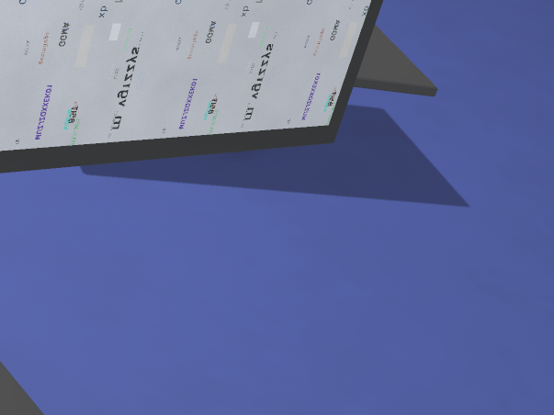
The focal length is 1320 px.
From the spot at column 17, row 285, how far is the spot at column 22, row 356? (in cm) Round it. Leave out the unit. 7
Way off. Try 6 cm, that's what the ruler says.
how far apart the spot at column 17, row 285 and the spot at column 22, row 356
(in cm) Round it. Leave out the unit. 6
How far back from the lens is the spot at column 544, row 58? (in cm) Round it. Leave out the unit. 124
